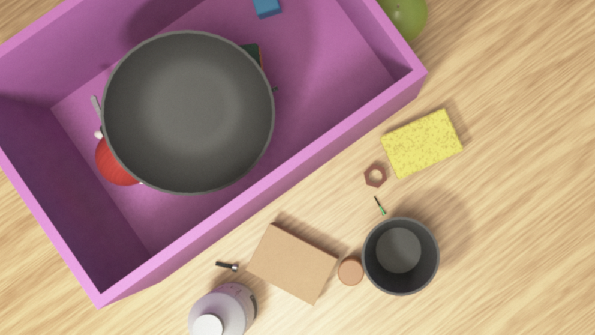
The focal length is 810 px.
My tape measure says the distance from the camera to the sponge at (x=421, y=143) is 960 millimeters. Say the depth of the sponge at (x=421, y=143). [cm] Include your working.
Distance = 96.0 cm (as stated)
Answer: 96.0 cm
